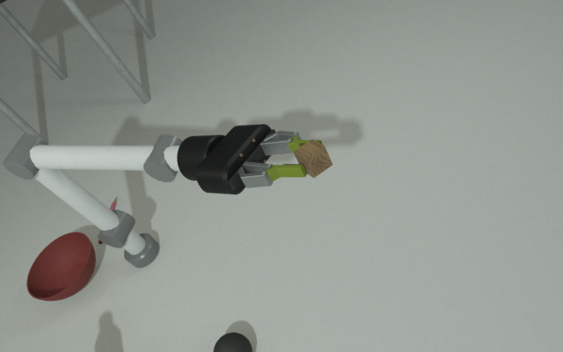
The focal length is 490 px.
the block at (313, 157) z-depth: 24.7 inches
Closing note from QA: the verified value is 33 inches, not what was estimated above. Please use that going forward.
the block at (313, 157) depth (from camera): 33 inches
